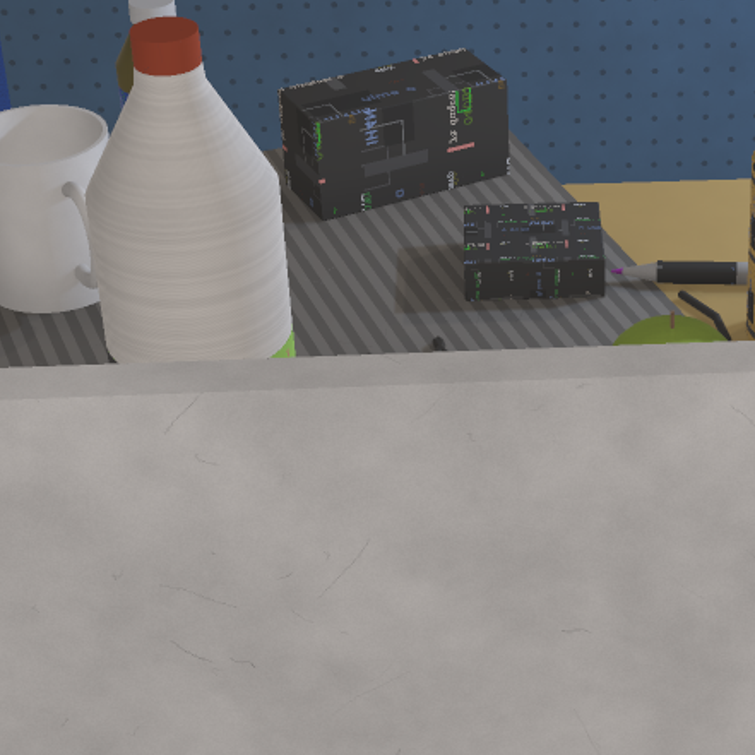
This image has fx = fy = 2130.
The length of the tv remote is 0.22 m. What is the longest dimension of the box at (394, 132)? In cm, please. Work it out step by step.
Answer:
Distance ≈ 147.7 cm
Opposite edges: (284, 158), (506, 109)
Size in pixels = √((506 − 284)² + (158 − 109)²) = 227 px
True size = distance × size in pixels / focal length = 147.7 × 227 / 2130 = 15.7 cm
